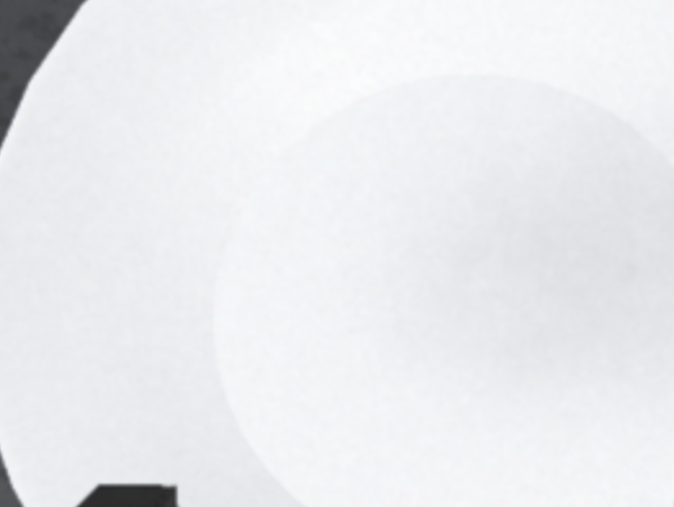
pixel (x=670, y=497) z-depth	20 cm
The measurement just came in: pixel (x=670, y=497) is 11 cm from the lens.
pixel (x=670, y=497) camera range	11 cm
